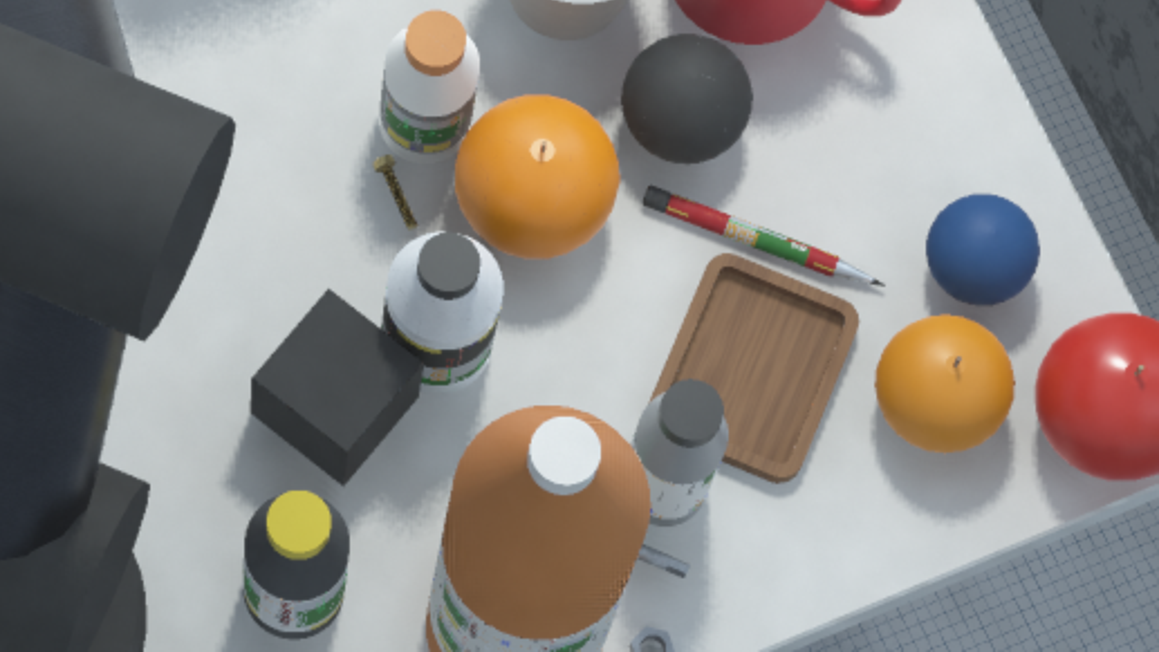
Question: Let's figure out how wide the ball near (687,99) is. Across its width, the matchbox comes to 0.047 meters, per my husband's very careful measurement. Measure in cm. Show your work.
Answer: Distance from the camera ≈ 204.7 cm
Edges: (622, 98), (752, 98)
Apparent size = 752 − 622 = 130 px
Focal length ≈ 4050 px
Actual size = distance from the camera × apparent size / focal length = 204.7 × 130 / 4050 = 6.6 cm
